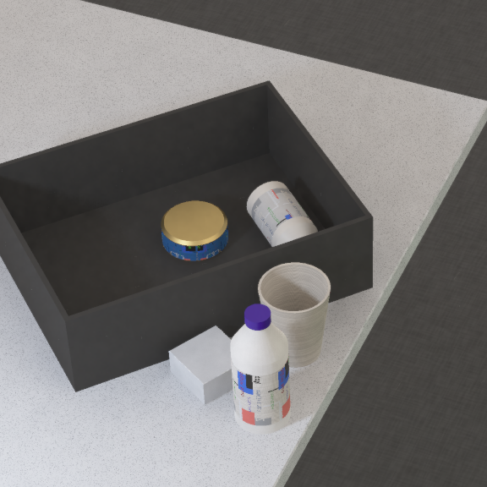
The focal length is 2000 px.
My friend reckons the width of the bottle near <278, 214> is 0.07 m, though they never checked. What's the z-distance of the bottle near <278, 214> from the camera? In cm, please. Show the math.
Actual size: about 5.9 cm
Opposite edges: (259, 229), (297, 202)
Size in the image = sqrt((297 - 259)^2 + (229 - 202)^2) = 47 px
Depth = focal length * actual size / size in the image = 2000 * 5.9 / 47 = 251.1 cm
